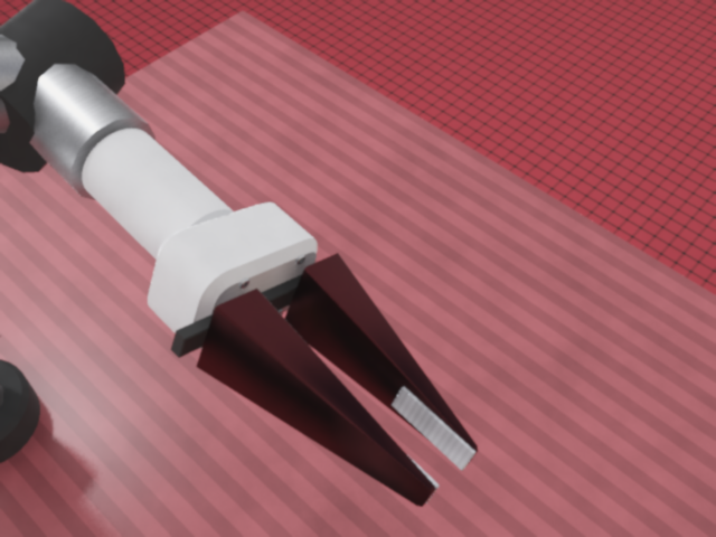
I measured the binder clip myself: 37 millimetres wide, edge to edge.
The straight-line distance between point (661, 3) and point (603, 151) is 769 millimetres.
